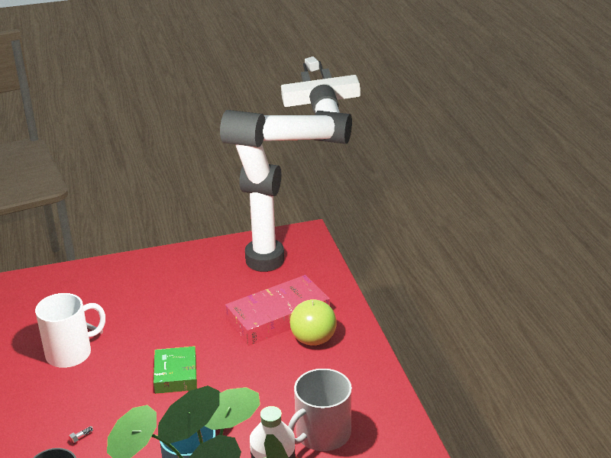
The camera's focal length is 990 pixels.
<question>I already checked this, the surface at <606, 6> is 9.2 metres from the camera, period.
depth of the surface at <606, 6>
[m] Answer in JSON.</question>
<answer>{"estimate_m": 9.2}</answer>
